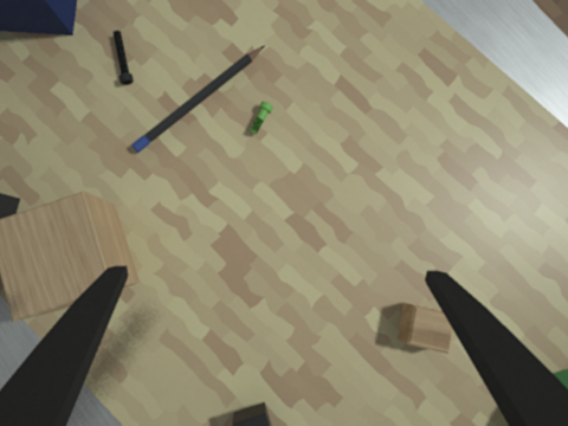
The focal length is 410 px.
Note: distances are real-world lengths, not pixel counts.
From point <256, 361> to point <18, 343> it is 16 centimeters.
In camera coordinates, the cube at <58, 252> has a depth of 22 centimeters.
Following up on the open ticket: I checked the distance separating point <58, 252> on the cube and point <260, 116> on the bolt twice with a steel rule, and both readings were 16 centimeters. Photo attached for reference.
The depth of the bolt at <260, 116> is 30 centimeters.
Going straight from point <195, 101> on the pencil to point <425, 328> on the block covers 22 centimeters.
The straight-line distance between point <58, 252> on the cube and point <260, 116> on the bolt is 16 centimeters.
